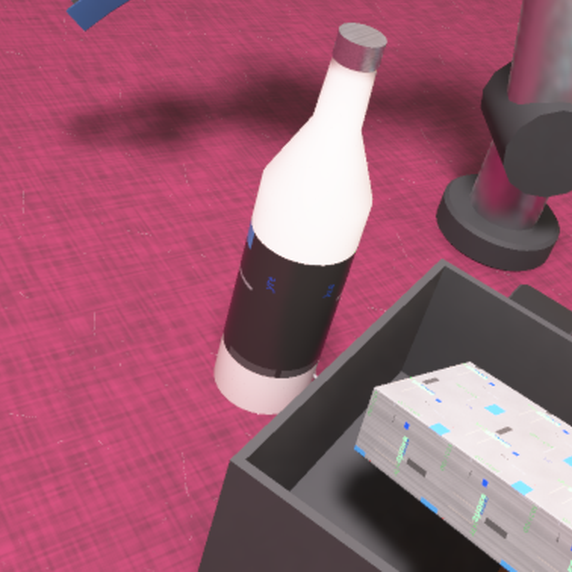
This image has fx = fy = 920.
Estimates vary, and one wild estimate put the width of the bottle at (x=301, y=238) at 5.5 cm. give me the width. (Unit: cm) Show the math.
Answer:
Distance ≈ 60.8 cm
Edge pixels: (256, 205), (362, 232)
Apparent size = √((362 - 256)² + (232 - 205)²) = 109 px
Physical size = distance × apparent size / focal length = 60.8 × 109 / 920 = 7.2 cm
